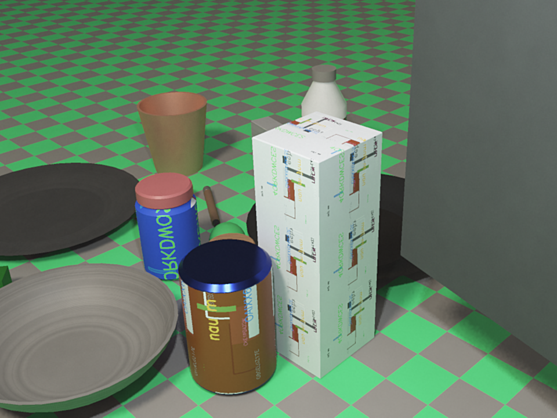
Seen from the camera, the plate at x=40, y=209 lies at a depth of 0.86 metres.
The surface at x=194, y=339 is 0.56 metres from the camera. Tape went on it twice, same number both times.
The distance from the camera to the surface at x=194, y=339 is 0.56 metres.
